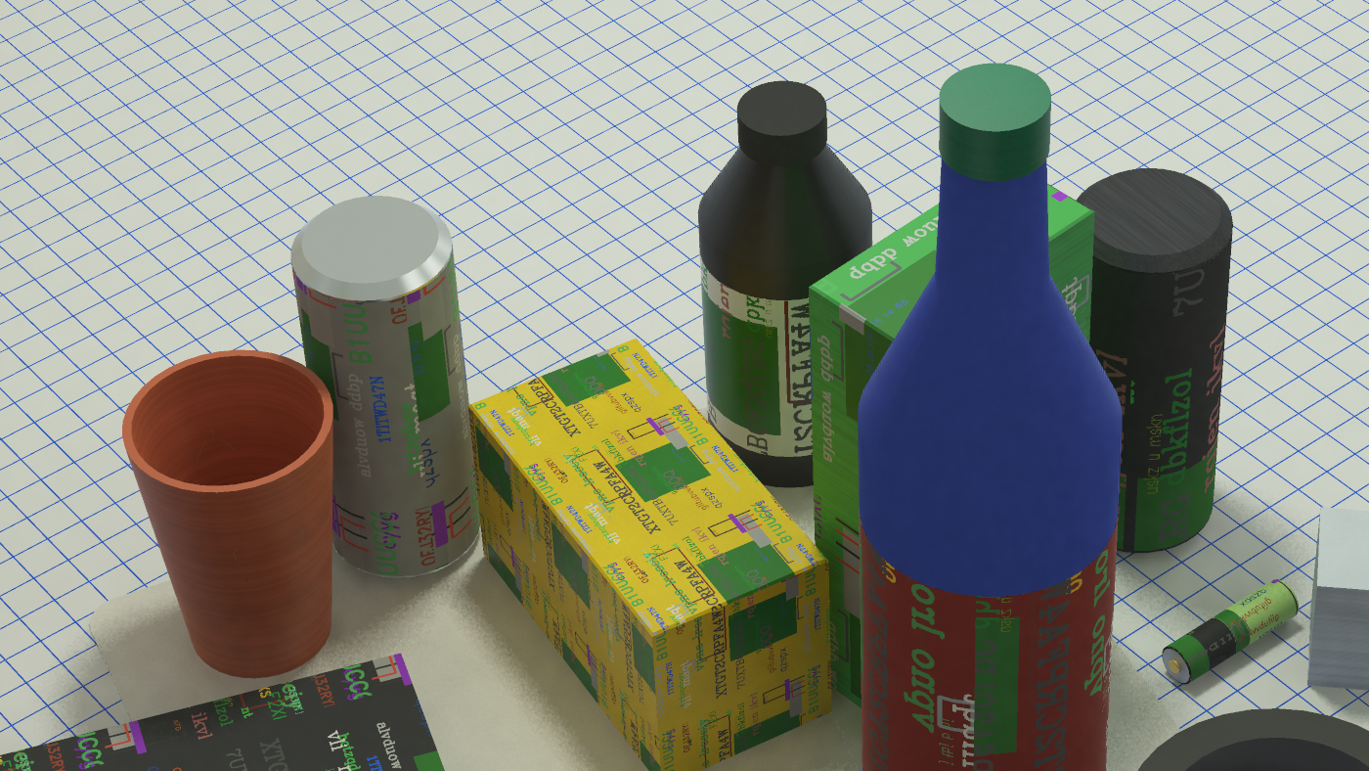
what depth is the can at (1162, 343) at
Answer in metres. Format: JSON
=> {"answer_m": 1.25}
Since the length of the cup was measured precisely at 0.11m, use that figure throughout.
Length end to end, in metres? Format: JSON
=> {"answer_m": 0.11}
